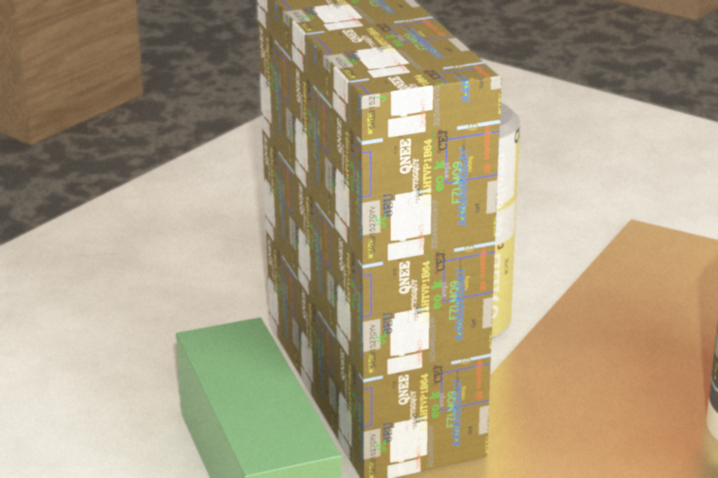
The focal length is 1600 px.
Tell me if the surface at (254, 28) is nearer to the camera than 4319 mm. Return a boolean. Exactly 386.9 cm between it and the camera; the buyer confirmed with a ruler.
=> true
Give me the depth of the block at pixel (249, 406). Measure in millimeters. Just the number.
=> 853
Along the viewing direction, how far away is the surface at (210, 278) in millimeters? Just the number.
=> 1095
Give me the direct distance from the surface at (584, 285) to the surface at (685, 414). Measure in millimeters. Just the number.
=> 157
